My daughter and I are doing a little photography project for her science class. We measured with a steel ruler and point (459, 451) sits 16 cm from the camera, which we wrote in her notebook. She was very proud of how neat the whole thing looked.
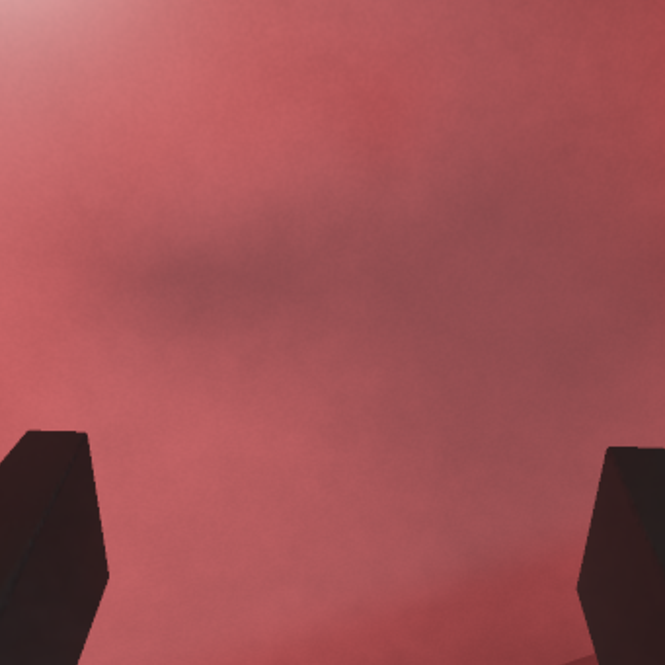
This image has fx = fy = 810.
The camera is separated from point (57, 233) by 12.7 cm.
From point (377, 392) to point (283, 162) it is 4.8 cm.
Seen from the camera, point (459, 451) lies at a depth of 16 cm.
